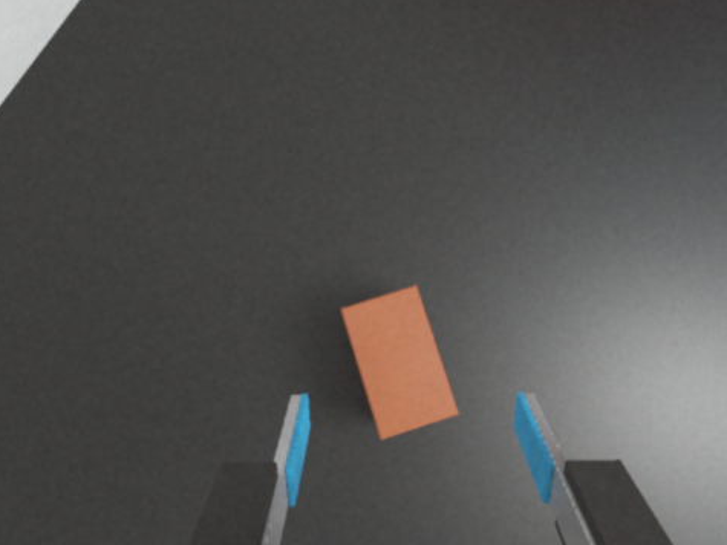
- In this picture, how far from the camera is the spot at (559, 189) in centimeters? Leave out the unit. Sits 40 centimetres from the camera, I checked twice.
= 40
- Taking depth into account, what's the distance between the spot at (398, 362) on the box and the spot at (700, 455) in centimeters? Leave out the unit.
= 24.7
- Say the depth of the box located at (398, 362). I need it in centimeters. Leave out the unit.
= 31.7
